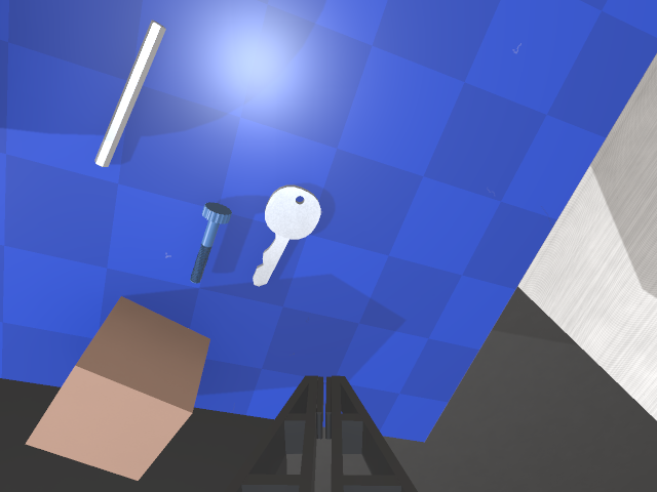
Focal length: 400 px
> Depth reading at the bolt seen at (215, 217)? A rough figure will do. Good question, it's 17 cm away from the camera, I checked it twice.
17 cm.
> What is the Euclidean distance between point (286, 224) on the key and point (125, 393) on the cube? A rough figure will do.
9 cm.
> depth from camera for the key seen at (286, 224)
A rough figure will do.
18 cm.
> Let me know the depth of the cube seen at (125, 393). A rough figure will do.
16 cm.
